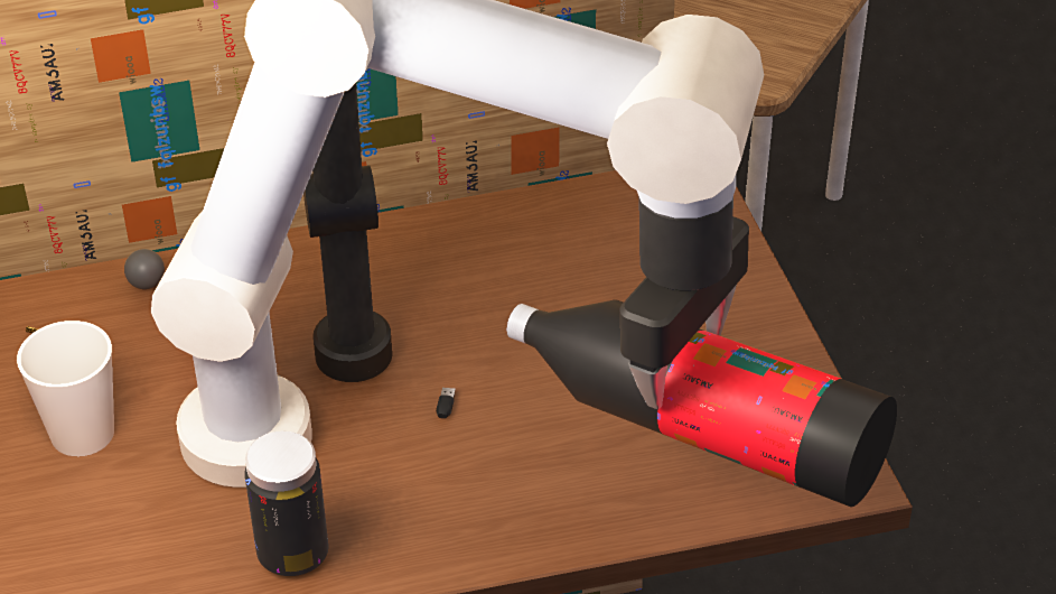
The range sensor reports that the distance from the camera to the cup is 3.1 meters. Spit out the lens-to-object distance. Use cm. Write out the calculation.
Distance from the camera = 310.0 cm (given)
So the depth is 310.0 cm.
